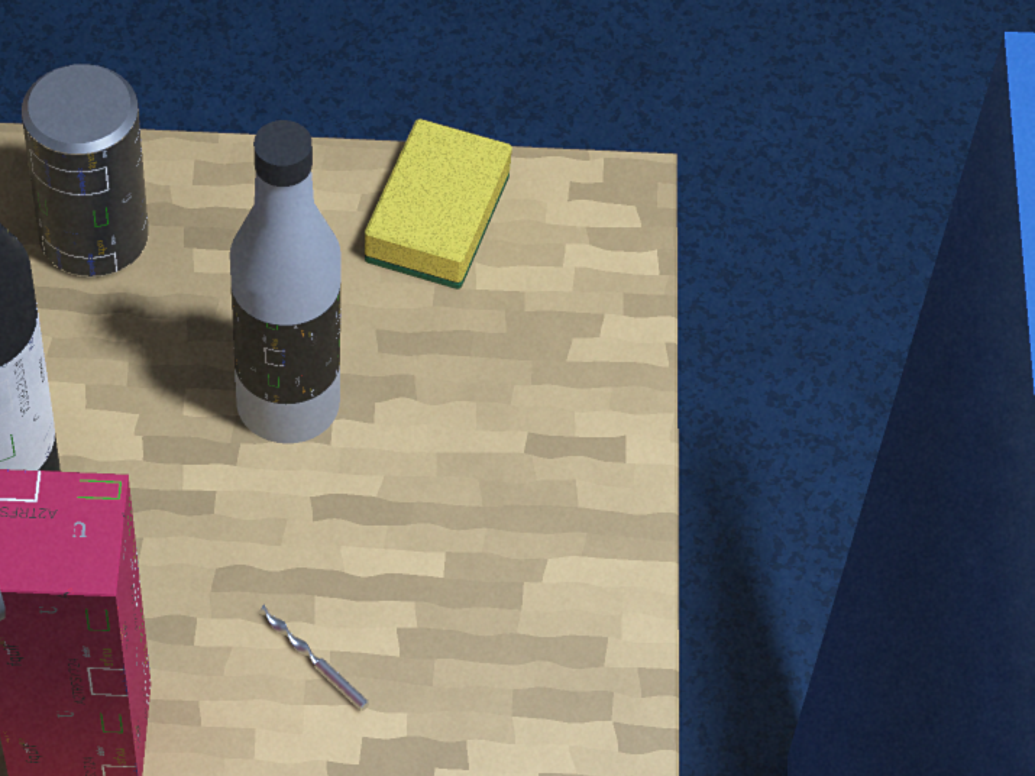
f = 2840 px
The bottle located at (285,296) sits 151 centimetres from the camera.
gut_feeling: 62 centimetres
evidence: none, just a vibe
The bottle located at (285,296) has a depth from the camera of 151 centimetres.
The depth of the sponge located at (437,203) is 168 centimetres.
